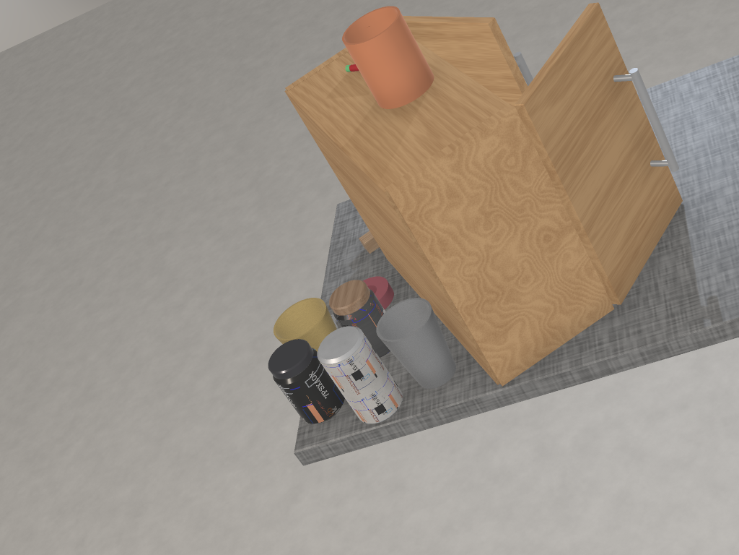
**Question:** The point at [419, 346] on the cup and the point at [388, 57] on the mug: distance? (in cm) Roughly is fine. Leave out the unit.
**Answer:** 36

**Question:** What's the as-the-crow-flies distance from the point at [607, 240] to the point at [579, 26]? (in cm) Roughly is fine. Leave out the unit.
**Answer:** 26

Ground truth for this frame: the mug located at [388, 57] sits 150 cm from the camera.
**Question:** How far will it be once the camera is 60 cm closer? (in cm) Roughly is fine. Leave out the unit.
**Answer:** 90

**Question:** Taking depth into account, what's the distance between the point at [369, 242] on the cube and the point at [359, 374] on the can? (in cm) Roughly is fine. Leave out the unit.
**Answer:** 40

